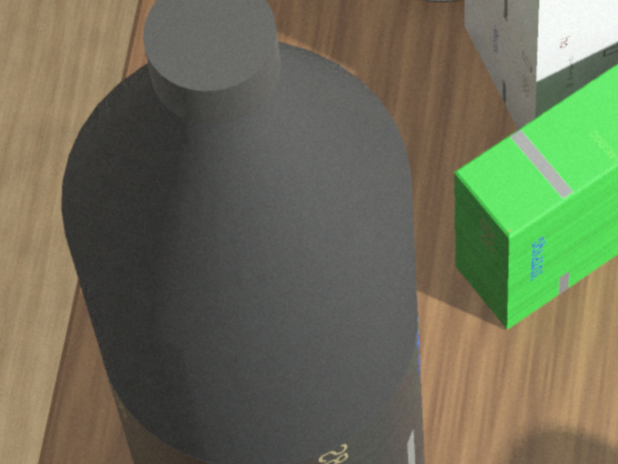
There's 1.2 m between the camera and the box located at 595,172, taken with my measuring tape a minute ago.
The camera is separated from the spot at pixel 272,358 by 0.938 m.
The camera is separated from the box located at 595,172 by 1.2 m.
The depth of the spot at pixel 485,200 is 1.197 m.
